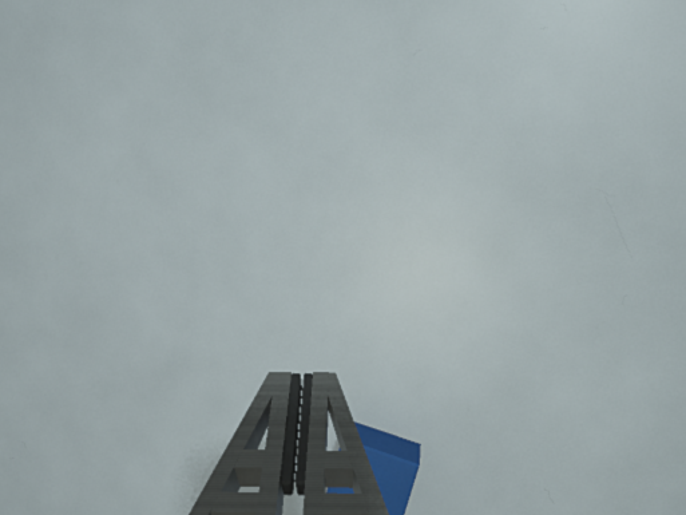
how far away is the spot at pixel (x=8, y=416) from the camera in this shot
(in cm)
29cm.

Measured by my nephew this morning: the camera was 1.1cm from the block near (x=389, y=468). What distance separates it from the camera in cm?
About 23cm, going by the photo. Is 1.1cm a typo?

